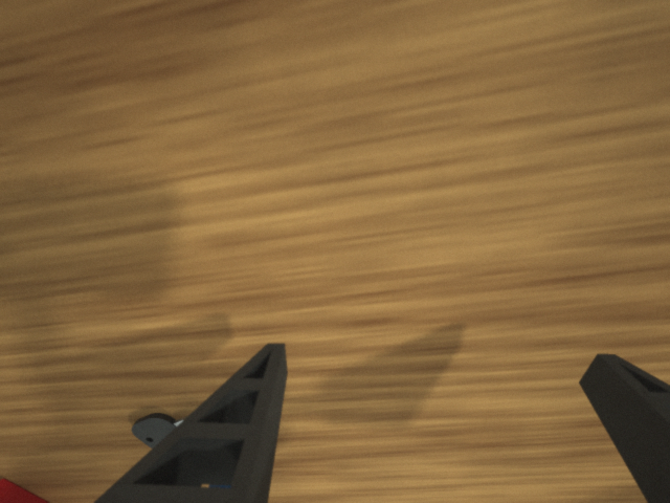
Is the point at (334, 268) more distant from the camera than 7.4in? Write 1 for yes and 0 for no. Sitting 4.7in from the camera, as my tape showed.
0
